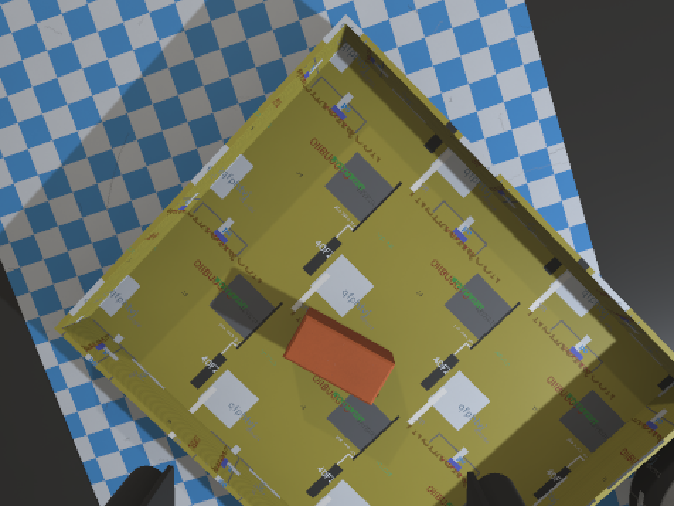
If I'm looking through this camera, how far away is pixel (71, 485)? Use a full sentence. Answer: The camera sees pixel (71, 485) at a depth of 29.7 centimetres.
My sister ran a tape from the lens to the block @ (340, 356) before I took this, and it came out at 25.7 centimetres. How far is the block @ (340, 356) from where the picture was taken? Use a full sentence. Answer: The camera sees the block @ (340, 356) at a depth of 25.7 centimetres.
